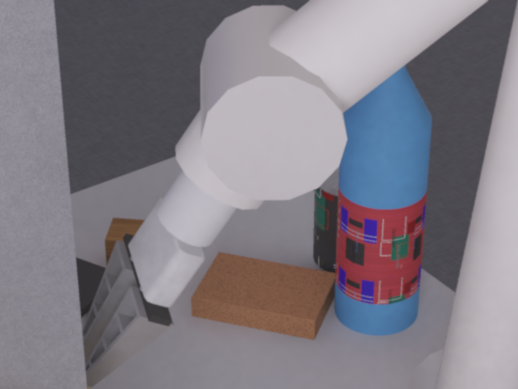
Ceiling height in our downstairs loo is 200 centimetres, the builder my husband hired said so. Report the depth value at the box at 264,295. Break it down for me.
Actual size: about 13.8 cm
Endpoints: (199, 283), (329, 307)
Apparent size = sqrt((329 - 199)^2 + (307 - 283)^2) = 132 px
Focal length: about 1500 px
Distance from the camera = focal length * actual size / apparent size = 1500 * 13.8 / 132 = 156.8 cm
